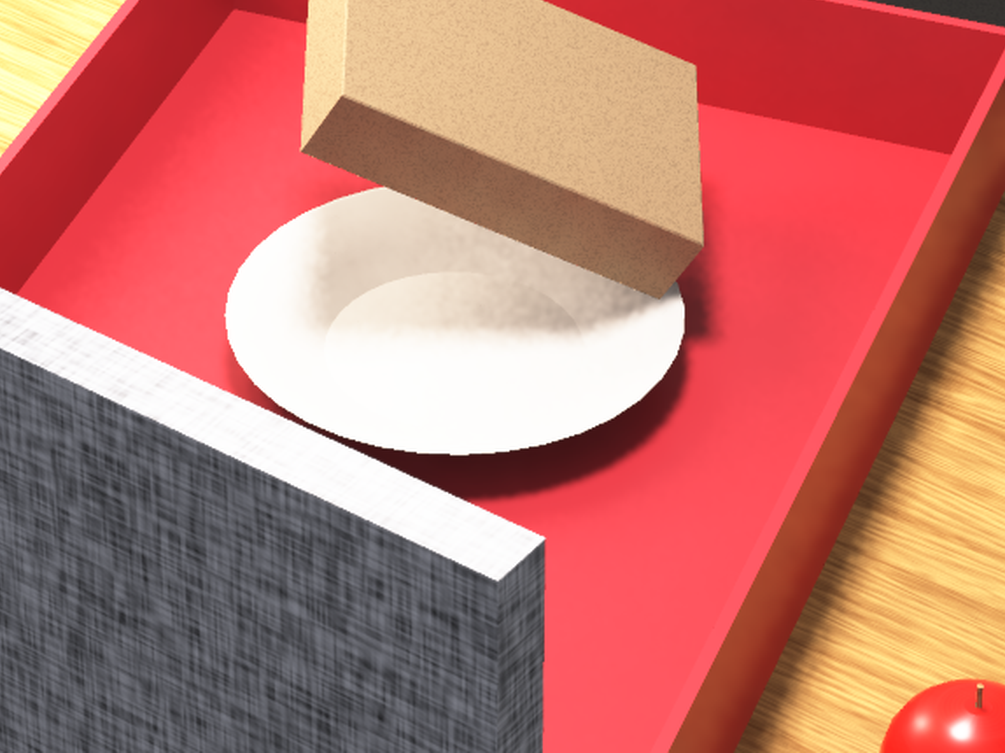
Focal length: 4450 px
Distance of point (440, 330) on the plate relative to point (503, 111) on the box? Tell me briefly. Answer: About 0.11 metres, straight-line.
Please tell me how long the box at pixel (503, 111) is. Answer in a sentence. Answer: I'd put the box at pixel (503, 111) at 0.19 metres.
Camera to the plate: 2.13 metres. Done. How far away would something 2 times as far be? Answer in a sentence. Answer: That comes to 4.26 metres.
